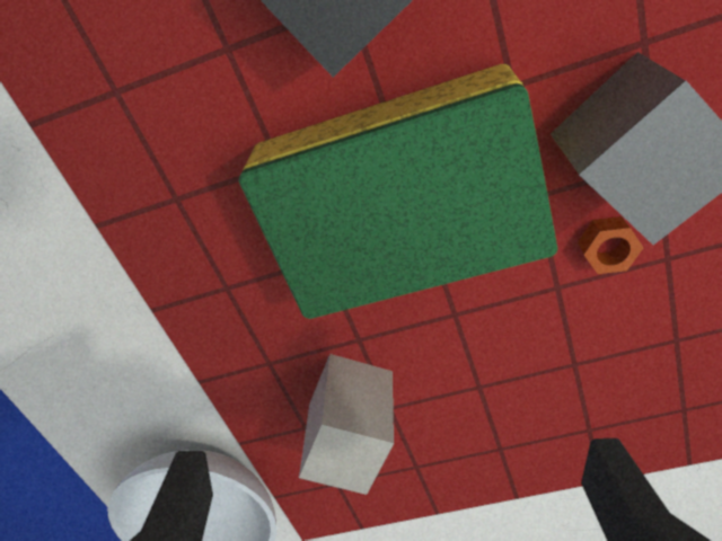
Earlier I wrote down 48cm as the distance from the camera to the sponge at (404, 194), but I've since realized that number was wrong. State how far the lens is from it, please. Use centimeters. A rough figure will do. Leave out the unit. 20
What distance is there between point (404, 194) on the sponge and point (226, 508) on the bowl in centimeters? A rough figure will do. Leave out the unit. 22
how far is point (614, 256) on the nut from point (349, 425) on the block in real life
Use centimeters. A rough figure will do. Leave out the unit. 13
